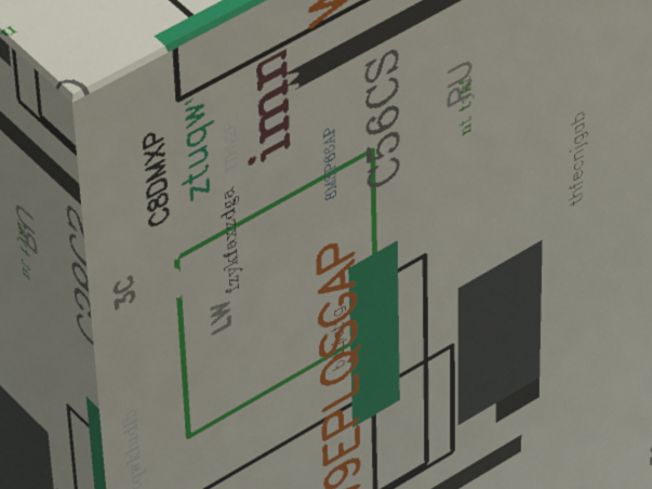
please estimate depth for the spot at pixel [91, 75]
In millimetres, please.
659

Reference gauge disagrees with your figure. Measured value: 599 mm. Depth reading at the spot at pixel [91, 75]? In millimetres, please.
599

